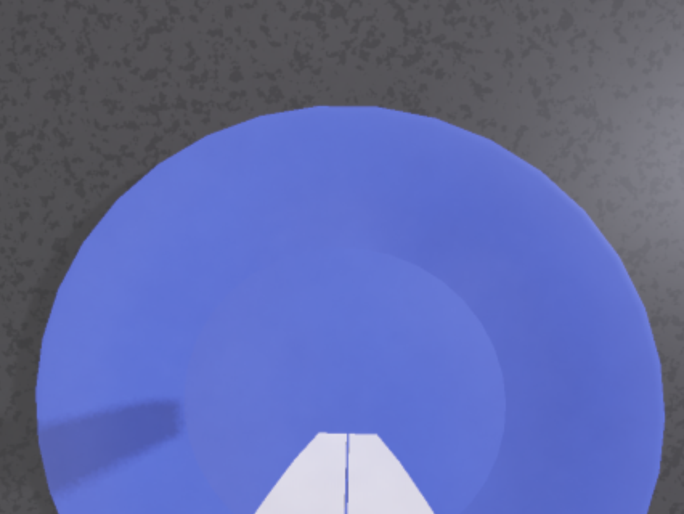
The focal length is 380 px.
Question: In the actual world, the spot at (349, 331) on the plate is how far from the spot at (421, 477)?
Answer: approx. 76 millimetres

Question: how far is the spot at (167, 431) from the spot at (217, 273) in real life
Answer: approx. 78 millimetres

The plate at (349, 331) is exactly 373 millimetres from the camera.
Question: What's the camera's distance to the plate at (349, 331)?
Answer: 373 millimetres

